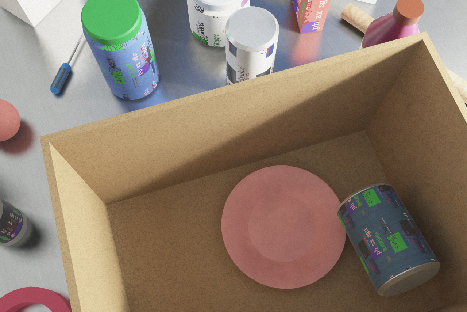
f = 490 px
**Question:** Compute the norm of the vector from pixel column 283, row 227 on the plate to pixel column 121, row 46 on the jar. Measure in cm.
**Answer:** About 29.8cm

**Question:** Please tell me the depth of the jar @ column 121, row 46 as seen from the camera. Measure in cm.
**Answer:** About 57.5cm

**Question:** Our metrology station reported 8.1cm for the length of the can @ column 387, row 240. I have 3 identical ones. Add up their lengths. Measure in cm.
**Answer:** 24.3cm

